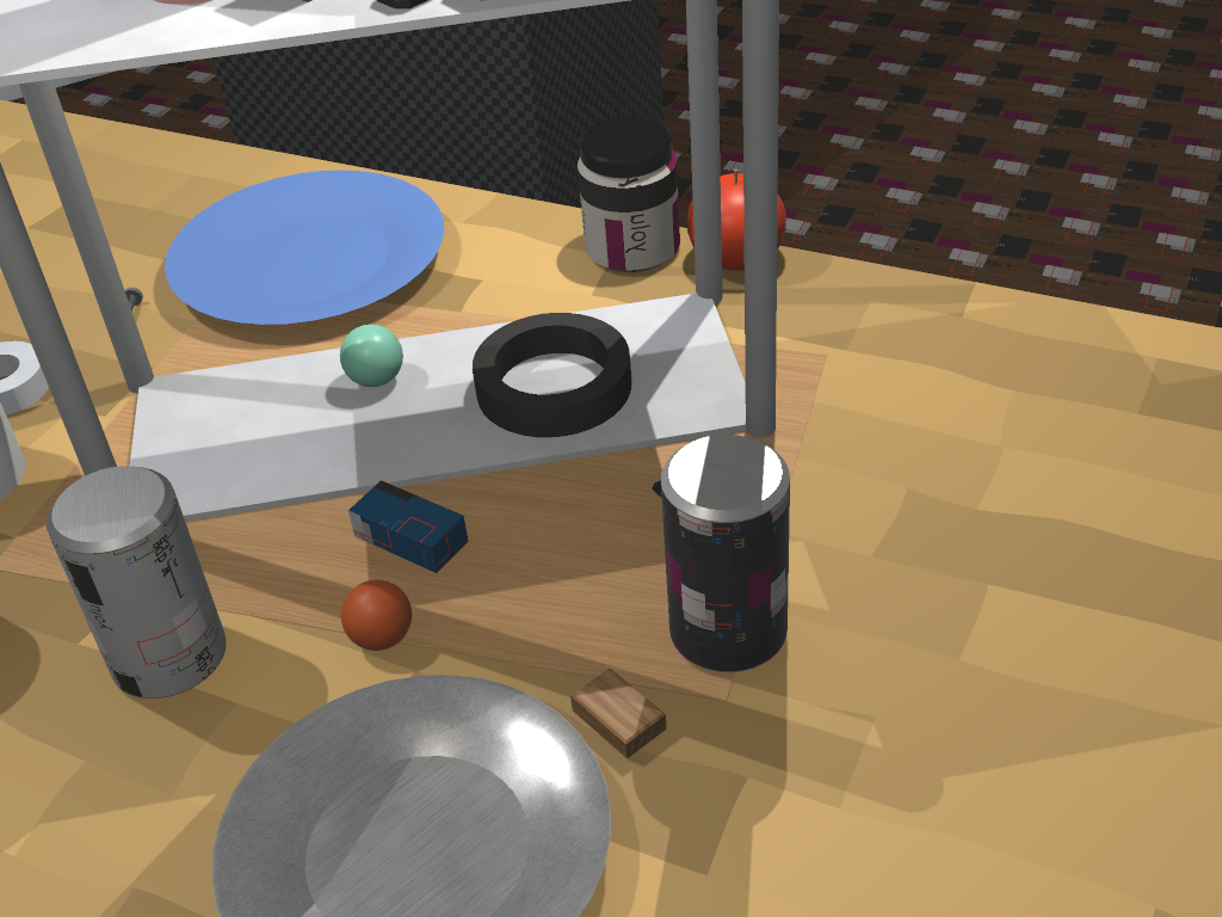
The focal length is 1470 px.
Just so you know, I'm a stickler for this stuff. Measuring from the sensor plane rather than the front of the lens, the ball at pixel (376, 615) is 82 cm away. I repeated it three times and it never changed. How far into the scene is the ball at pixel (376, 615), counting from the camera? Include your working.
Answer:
Depth ~ 82.0 cm (from the question)
There's nothing to calculate: the depth is 82.0 cm.
